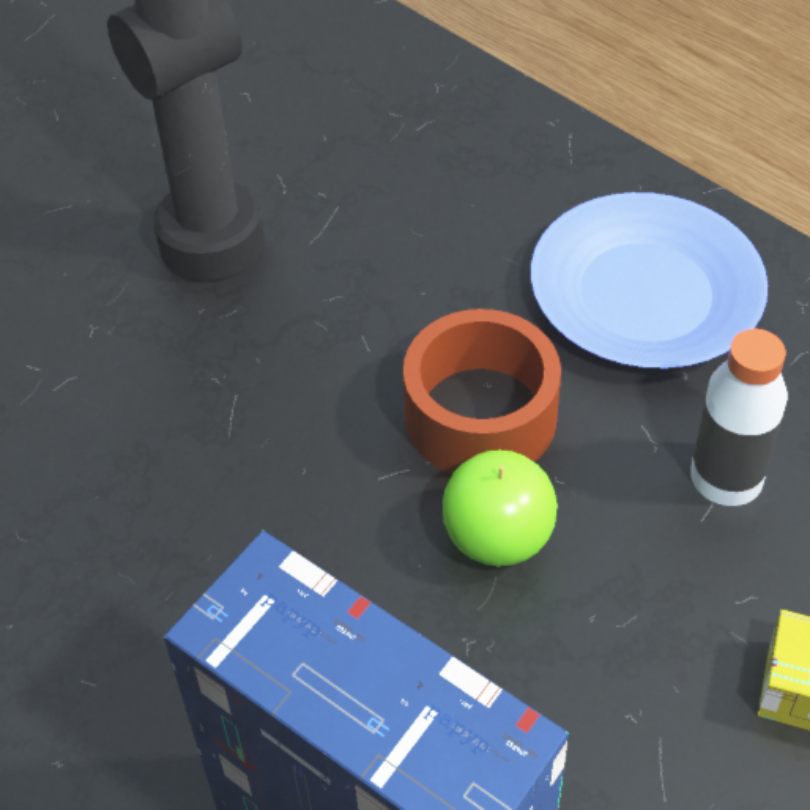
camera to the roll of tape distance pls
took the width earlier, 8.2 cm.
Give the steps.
Real size ≈ 8.2 cm (your figure)
Endpoints: (404, 391), (558, 391)
Size in the image = 558 - 404 = 154 px
Focal length ≈ 1410 px
Distance = focal length · real size / size in the image = 1410 · 8.2 / 154 = 75.1 cm
